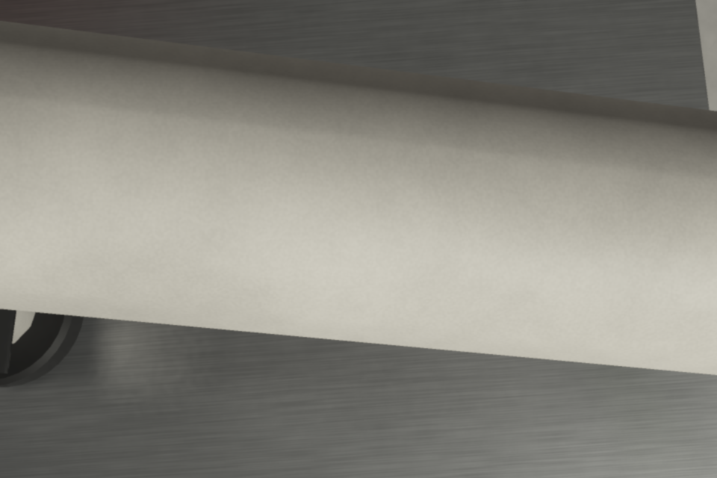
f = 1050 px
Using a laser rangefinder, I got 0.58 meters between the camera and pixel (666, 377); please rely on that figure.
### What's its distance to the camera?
0.58 meters

